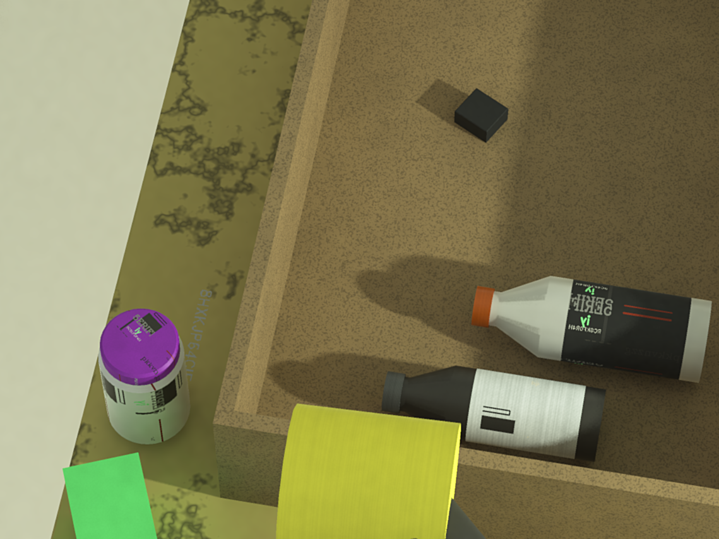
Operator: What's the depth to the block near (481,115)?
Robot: 2.18 metres.
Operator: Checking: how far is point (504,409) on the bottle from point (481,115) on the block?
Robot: 0.28 metres.
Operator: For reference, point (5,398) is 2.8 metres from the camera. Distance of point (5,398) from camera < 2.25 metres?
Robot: No.
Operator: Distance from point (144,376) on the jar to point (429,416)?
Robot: 0.21 metres.
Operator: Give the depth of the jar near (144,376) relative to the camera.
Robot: 1.95 metres.
